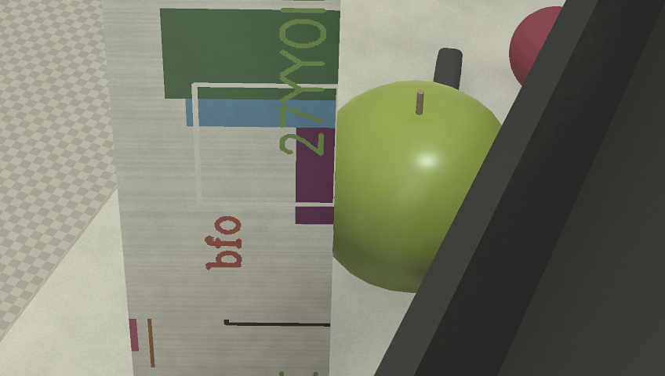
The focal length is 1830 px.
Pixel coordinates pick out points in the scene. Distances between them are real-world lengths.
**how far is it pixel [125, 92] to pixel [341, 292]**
Straight-line distance, pixel [125, 92] to pixel [341, 292]: 19.8 centimetres.

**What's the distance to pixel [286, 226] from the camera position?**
The camera sees pixel [286, 226] at a depth of 56.8 centimetres.

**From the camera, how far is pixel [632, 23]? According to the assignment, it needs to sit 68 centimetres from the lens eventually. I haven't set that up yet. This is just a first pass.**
Relative to the camera, pixel [632, 23] sits at a depth of 74.6 centimetres.

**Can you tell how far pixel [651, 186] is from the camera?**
Pixel [651, 186] is at a depth of 74.5 centimetres.

